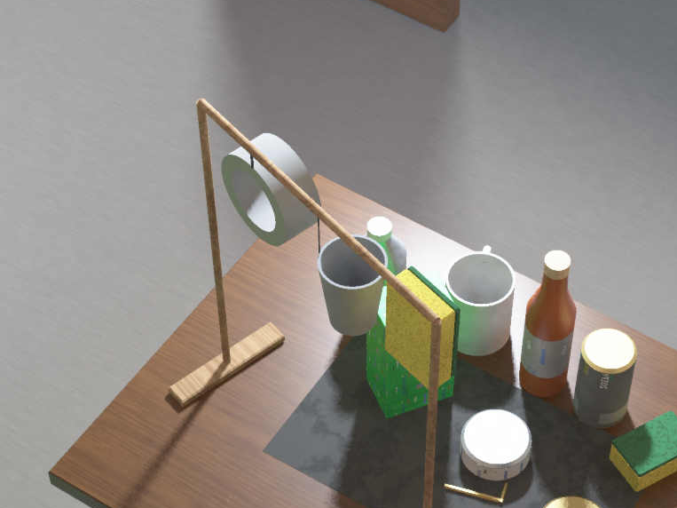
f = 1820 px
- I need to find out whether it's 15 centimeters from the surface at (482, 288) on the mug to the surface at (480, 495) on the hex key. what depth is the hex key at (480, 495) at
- Approx. 216 centimeters
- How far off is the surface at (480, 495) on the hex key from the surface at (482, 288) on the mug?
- Approx. 29 centimeters
